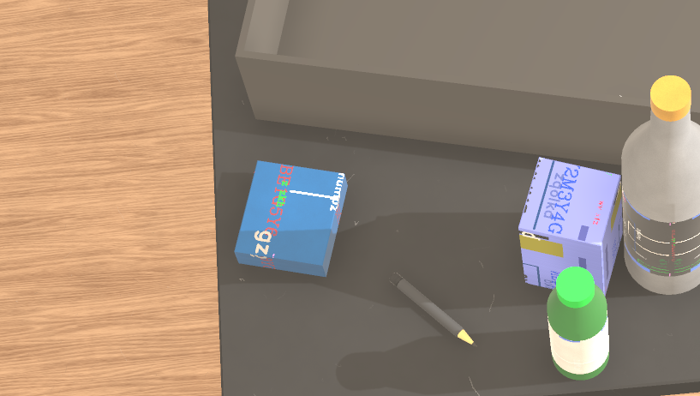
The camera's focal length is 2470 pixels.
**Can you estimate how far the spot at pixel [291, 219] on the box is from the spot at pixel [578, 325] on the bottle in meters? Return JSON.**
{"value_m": 0.3}

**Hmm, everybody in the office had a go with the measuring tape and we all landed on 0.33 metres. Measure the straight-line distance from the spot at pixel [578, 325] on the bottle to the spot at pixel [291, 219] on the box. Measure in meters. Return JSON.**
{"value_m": 0.33}

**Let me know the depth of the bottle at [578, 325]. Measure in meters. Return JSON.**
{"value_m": 2.19}

